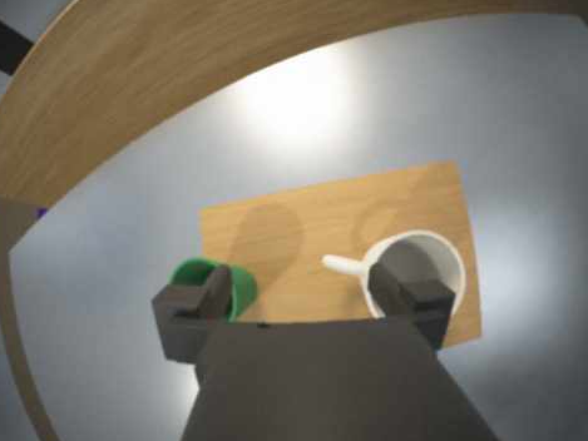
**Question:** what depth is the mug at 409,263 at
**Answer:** about 25.9 cm

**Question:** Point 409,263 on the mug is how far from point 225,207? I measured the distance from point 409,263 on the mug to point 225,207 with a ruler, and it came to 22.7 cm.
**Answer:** 22.7 cm

